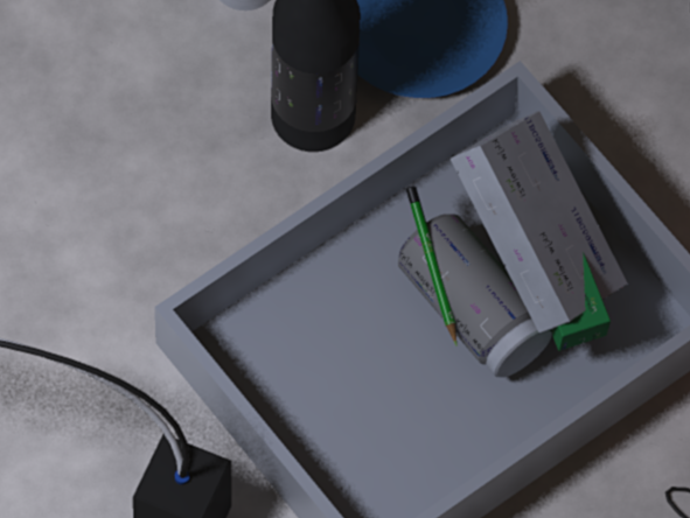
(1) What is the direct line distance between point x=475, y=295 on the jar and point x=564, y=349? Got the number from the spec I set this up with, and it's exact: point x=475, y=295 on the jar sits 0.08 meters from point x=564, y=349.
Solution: 0.08 meters.
